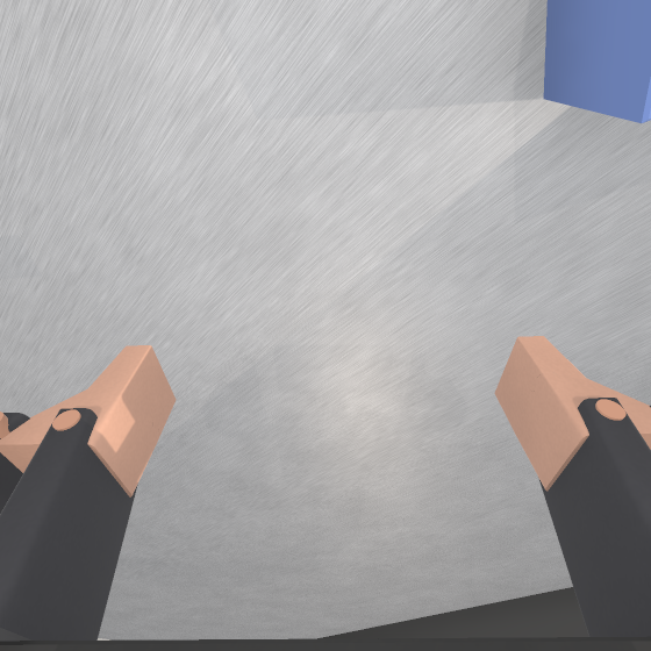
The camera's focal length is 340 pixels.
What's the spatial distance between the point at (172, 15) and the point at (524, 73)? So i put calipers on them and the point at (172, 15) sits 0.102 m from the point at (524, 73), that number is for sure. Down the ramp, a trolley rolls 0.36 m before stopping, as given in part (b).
0.102 m
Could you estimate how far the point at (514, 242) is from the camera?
0.137 m
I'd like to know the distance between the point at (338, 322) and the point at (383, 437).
0.102 m
